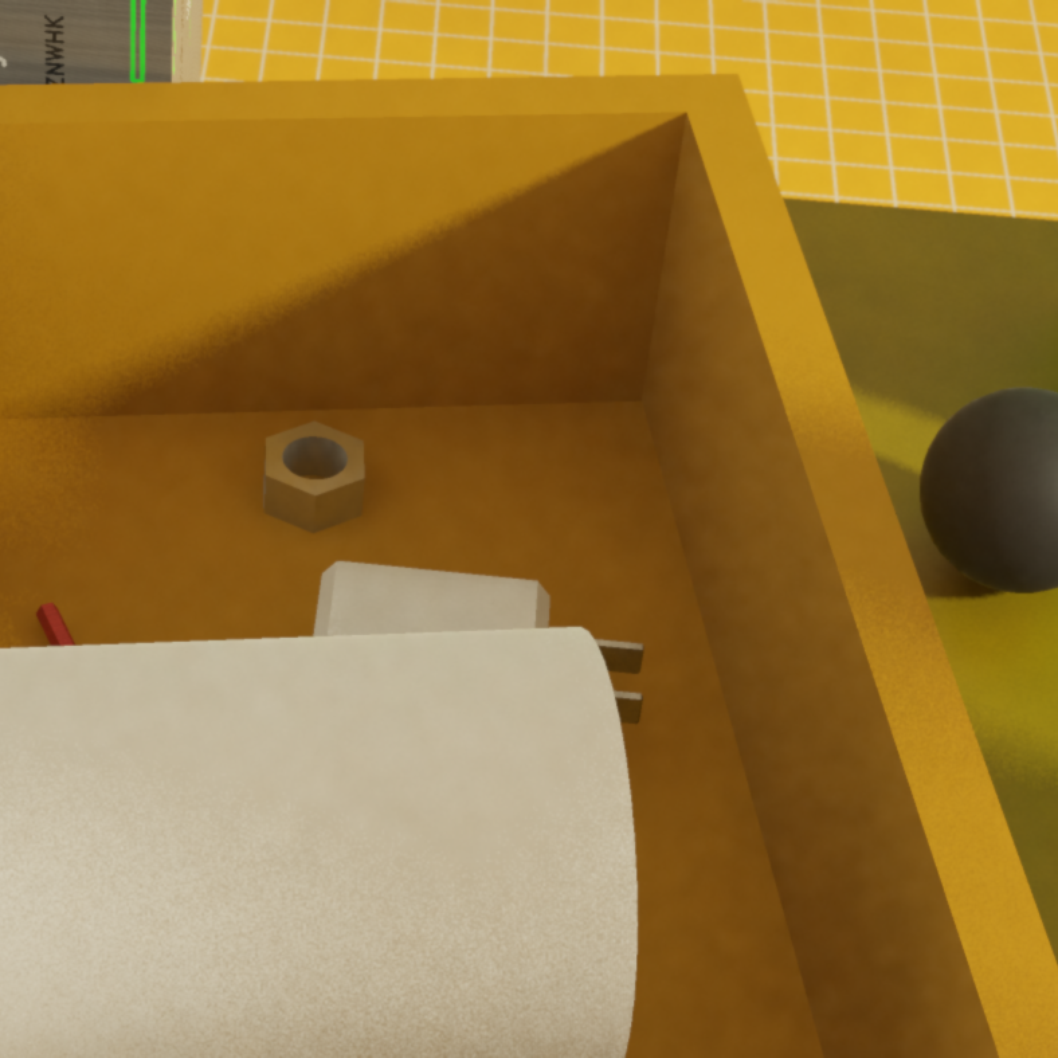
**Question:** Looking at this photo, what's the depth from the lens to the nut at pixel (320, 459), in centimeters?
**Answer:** 59.5

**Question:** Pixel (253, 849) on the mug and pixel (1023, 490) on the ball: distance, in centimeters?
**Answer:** 21.6

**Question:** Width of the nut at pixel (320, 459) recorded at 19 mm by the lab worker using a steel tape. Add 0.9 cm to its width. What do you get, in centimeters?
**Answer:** 2.8

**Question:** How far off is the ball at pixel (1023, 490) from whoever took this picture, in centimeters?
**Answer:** 55.3

